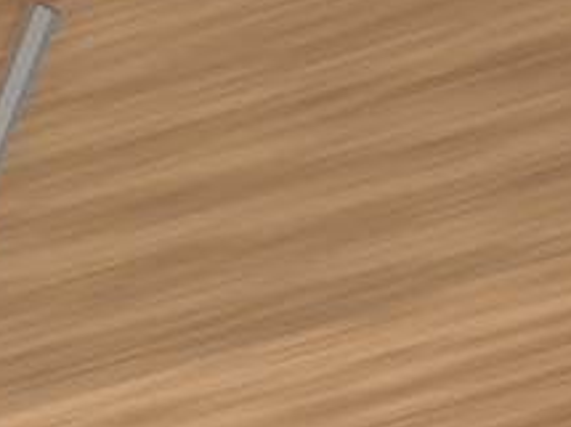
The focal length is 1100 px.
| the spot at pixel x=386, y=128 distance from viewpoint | 33 centimeters. |
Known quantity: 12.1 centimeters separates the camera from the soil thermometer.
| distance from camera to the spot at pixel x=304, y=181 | 33.1 centimeters. |
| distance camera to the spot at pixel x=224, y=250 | 33.3 centimeters. |
